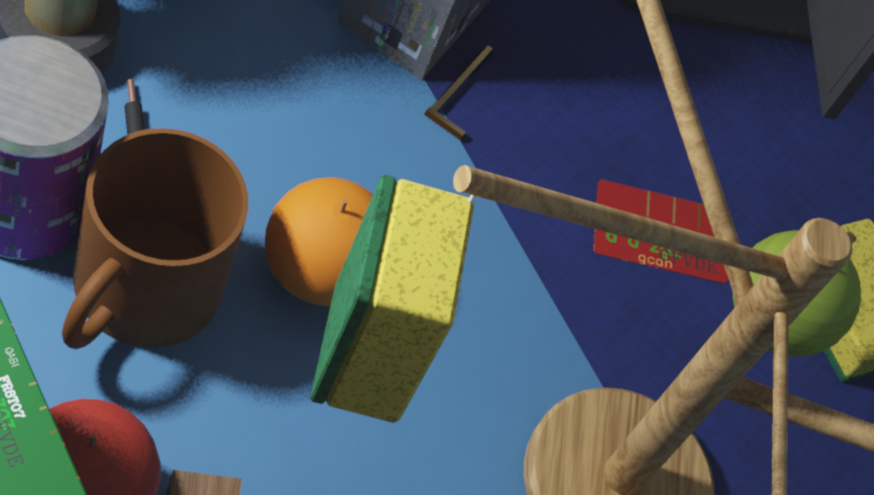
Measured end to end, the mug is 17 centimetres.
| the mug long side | 17 centimetres. |
